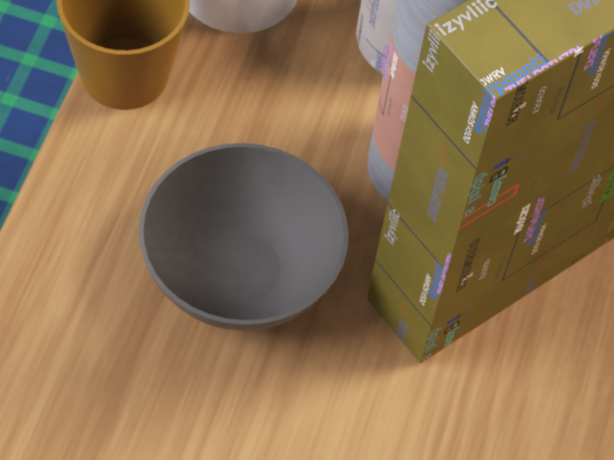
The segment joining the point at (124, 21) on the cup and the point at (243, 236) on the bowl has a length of 7.1 in.
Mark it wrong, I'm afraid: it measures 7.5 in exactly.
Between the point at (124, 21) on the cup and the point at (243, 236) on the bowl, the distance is 7.5 in.
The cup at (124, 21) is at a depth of 54.2 in.
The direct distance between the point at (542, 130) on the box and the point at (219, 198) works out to 12 in.
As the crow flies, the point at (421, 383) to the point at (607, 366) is 5.1 in.
